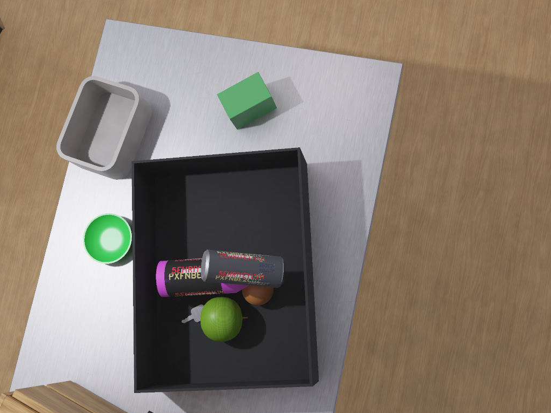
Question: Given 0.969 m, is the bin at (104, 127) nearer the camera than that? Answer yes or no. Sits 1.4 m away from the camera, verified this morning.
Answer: no

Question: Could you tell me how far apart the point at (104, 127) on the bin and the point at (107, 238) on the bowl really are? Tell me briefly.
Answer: Straight line: 0.223 m.

